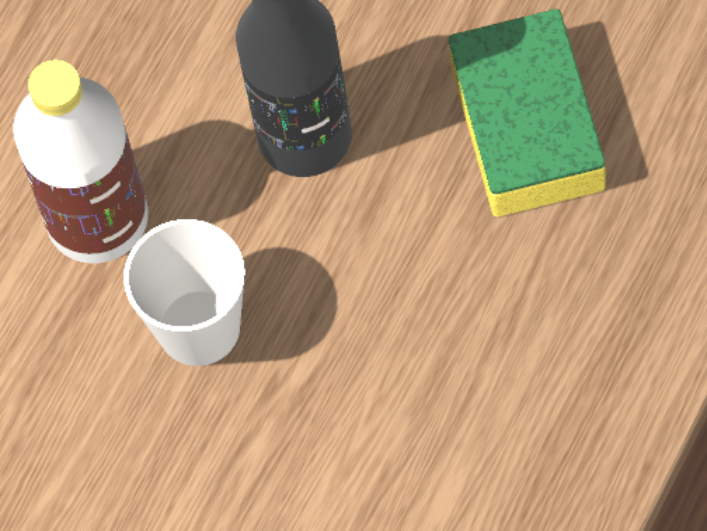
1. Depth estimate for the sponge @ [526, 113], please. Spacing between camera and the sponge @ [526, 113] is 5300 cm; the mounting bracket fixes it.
It looks closer to 236 cm, so I'd double-check that 5300 cm.
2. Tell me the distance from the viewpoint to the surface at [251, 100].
233 cm
